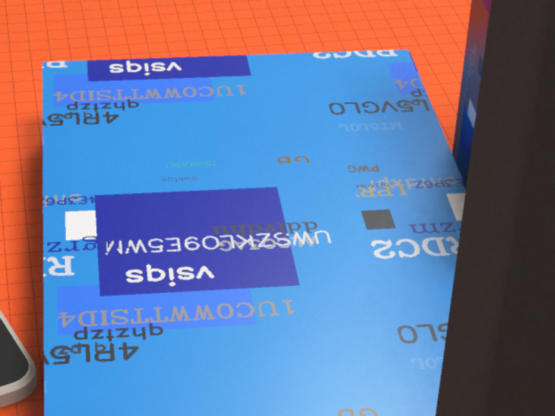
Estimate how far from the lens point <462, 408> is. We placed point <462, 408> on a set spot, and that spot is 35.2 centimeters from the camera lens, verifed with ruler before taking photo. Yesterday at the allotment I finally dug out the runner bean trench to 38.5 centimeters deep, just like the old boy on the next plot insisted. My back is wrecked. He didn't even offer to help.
35.2 centimeters

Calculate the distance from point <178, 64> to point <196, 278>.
17.8 centimeters

